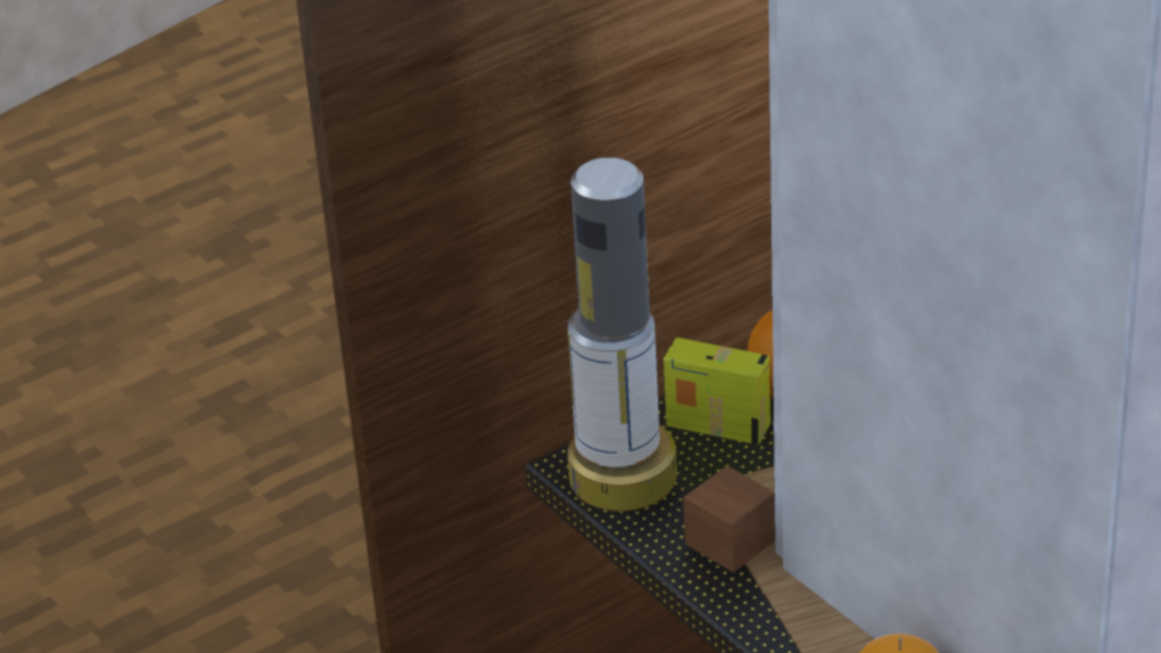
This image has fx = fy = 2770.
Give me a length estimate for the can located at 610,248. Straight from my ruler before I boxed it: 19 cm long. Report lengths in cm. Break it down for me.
Physical size ≈ 19.0 cm (from the question)
Answer: 19.0 cm
